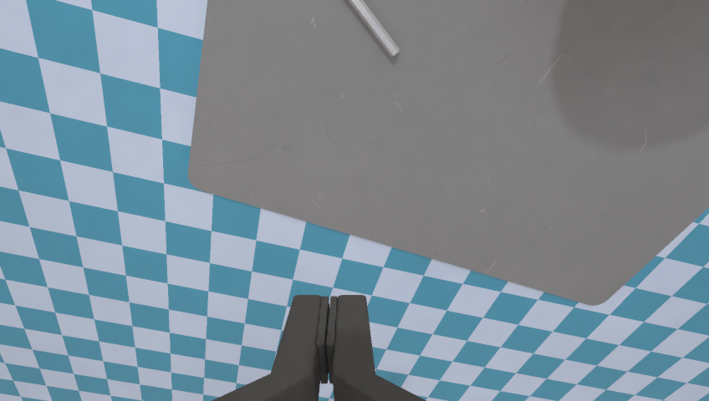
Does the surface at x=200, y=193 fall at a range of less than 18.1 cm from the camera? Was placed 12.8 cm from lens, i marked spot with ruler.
Yes.
